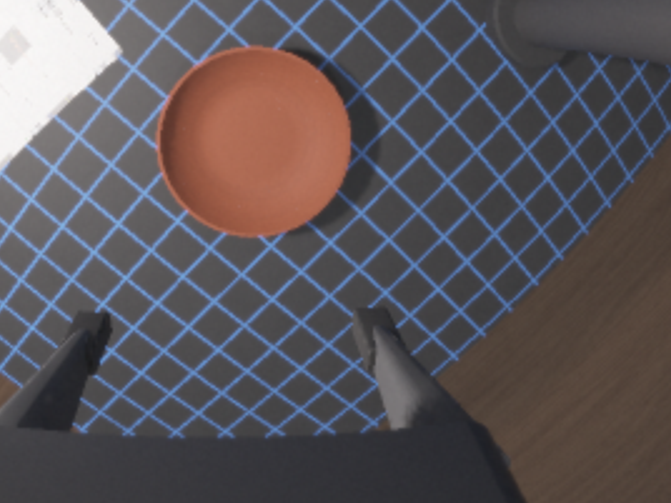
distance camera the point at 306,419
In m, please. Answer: 0.561 m.
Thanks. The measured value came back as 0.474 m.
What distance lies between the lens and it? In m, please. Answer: 0.474 m.
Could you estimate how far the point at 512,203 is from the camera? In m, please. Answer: 0.423 m.
